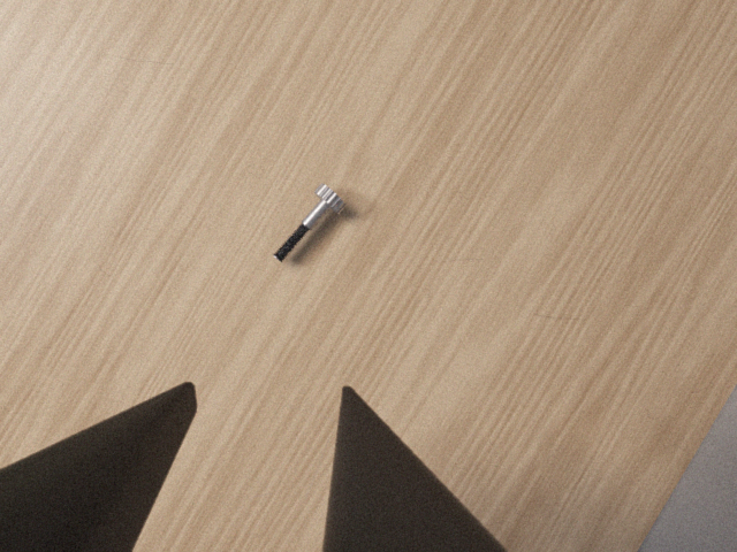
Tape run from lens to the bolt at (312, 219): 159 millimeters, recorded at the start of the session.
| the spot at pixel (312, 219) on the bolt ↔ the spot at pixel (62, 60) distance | 91 millimeters |
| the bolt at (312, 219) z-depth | 159 millimeters |
